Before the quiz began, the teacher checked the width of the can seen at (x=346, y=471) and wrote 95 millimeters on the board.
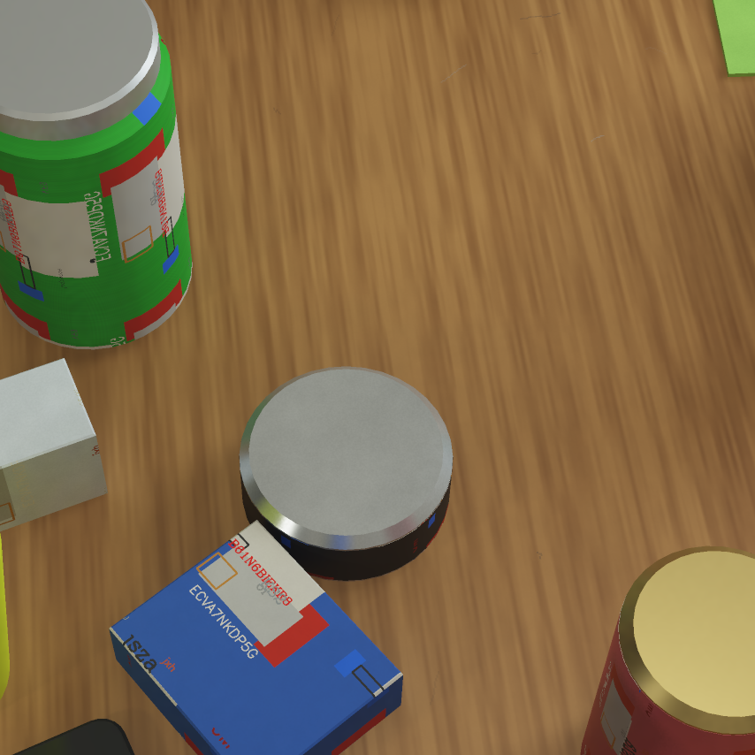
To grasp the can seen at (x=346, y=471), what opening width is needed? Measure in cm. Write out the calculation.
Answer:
Actual size = 9.5 cm, as given
No estimate is needed, so the answer is 9.5 cm.
